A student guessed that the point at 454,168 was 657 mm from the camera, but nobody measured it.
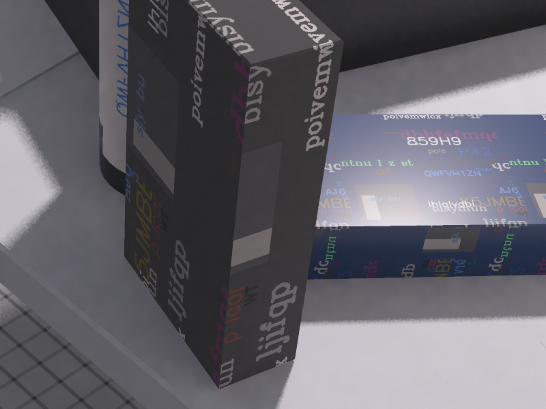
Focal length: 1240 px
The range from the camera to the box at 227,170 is 471 mm.
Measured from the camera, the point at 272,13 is 457 mm away.
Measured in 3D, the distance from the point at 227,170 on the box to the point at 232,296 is 62 mm.
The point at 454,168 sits 621 mm from the camera.
